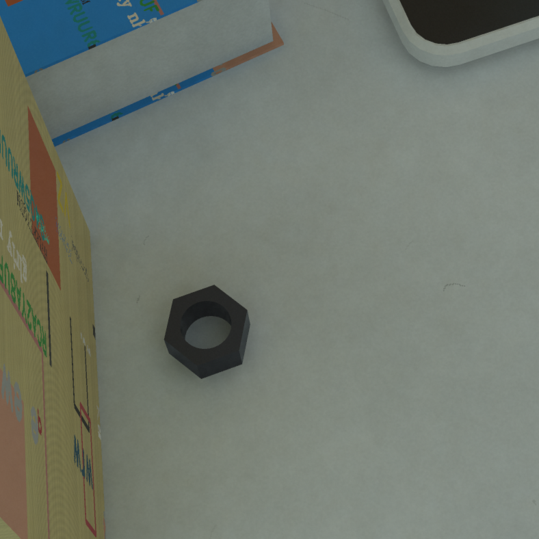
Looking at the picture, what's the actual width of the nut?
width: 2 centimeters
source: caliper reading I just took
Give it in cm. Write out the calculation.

Real size = 2.0 cm (your figure)
Answer: 2.0 cm
